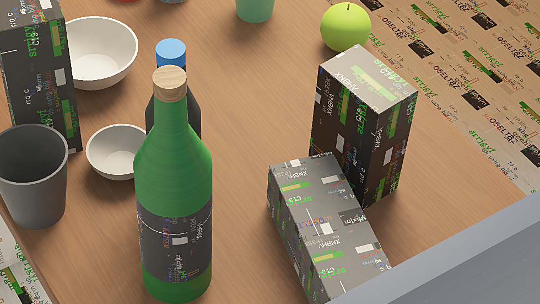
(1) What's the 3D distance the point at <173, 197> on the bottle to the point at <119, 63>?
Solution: 41.4 cm
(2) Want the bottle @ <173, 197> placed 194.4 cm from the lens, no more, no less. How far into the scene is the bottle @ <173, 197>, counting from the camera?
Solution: 94.2 cm
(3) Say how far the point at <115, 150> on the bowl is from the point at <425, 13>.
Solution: 179.2 cm
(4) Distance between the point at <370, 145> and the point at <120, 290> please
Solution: 31.2 cm
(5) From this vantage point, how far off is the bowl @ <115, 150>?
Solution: 121.2 cm
